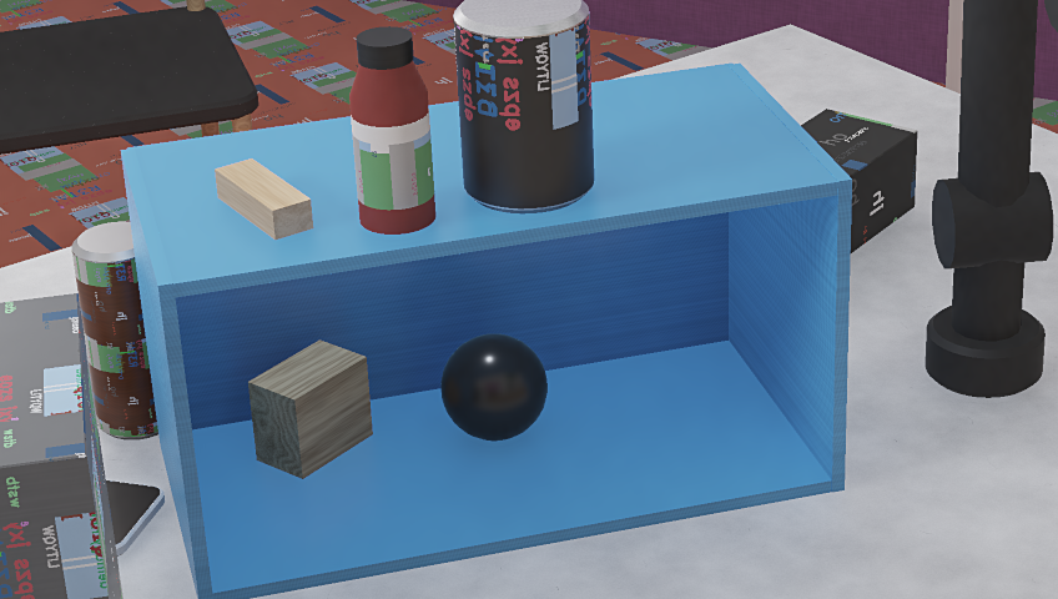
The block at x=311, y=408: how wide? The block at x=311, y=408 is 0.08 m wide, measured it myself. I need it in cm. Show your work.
True size ~ 8.0 cm (as stated)
There's nothing to calculate: the width is 8.0 cm.
